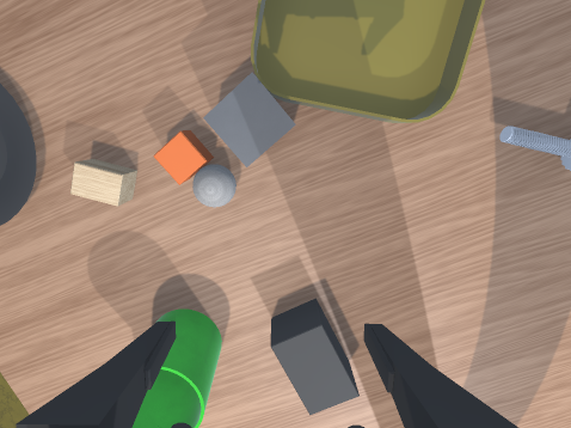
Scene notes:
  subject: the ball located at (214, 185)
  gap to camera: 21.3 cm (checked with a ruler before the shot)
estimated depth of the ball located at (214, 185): 21.3 cm
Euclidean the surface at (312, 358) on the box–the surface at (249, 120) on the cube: 17.8 cm
